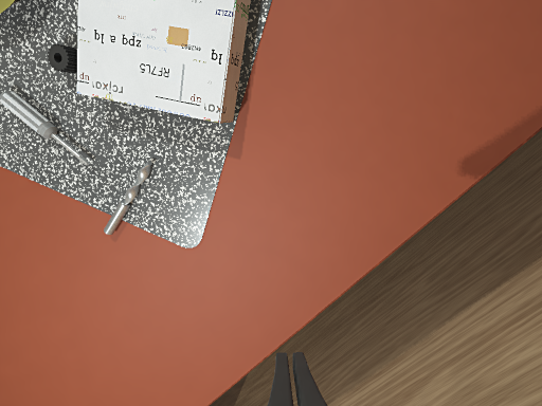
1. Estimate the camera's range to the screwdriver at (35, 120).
309 mm
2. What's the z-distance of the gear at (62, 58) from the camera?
285 mm
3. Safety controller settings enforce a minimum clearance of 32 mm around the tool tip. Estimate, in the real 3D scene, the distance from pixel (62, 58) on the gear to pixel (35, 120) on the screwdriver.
64 mm
